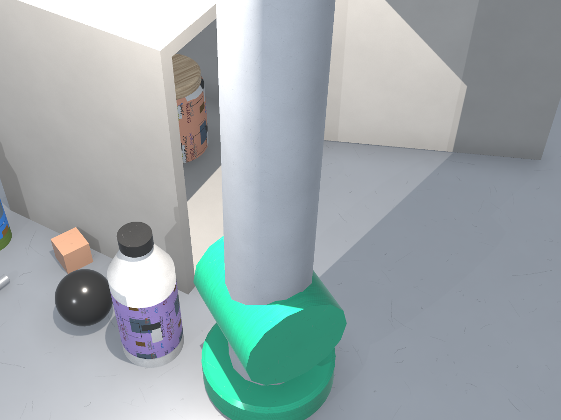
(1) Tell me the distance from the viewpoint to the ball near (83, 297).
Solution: 30.8 inches
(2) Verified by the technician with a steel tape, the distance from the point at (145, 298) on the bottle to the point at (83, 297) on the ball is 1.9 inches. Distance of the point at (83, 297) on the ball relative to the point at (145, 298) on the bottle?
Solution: 1.9 inches
